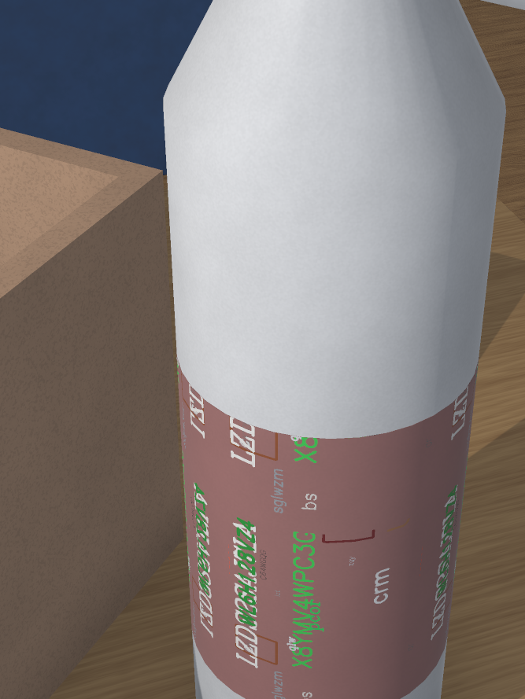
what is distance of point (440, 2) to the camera 30.6 cm
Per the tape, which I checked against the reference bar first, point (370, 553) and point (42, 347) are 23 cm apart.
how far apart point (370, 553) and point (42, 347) 23 cm
